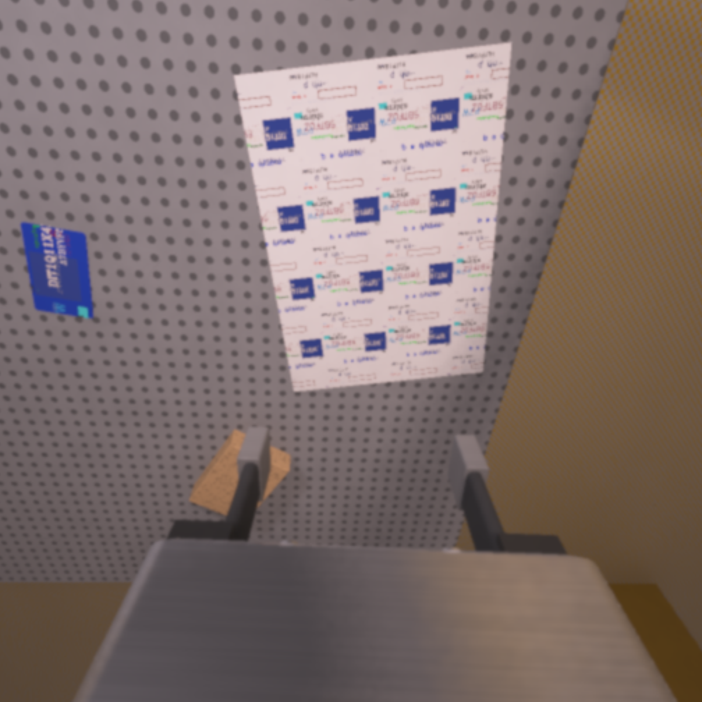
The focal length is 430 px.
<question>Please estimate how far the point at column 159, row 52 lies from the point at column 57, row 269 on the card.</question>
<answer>Measured in 3D, the distance from the point at column 57, row 269 on the card to the point at column 159, row 52 is 0.21 m.</answer>
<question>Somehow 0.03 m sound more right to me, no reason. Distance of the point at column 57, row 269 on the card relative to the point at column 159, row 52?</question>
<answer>The distance from the point at column 57, row 269 on the card to the point at column 159, row 52 is 0.21 m.</answer>
